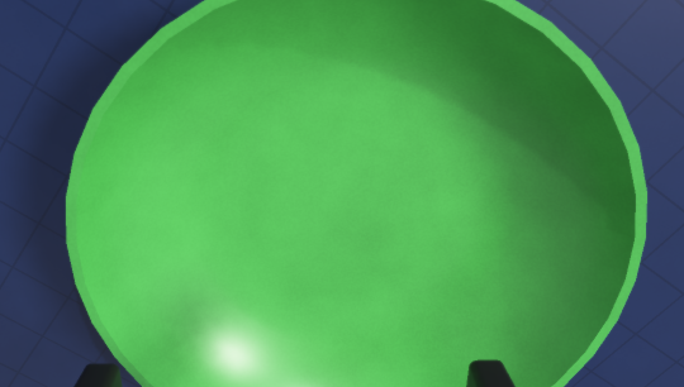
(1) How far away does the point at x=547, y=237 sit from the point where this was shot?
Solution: Roughly 7.9 inches.
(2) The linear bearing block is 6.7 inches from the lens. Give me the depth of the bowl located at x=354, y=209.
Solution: 8.1 inches.
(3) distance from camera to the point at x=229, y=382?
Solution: I'd estimate 8.5 inches.
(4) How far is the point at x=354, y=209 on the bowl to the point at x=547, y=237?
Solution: Around 2.5 inches, point to point.
